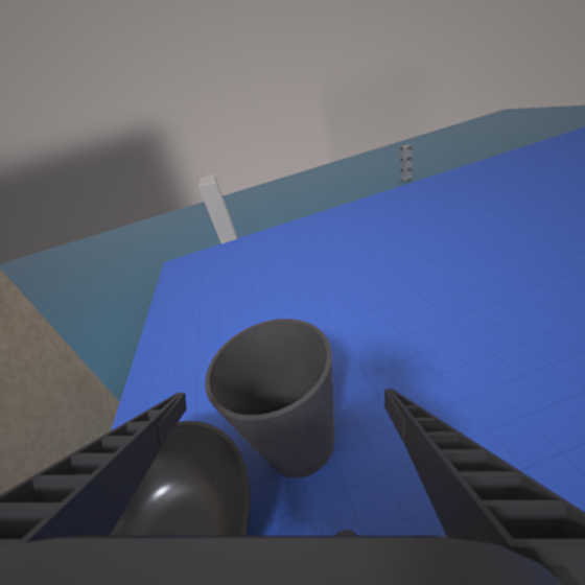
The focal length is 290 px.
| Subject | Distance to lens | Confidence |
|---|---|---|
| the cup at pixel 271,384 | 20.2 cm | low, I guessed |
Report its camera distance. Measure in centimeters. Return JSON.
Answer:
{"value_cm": 24.9}
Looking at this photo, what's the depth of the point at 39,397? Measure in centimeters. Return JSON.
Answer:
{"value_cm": 58.6}
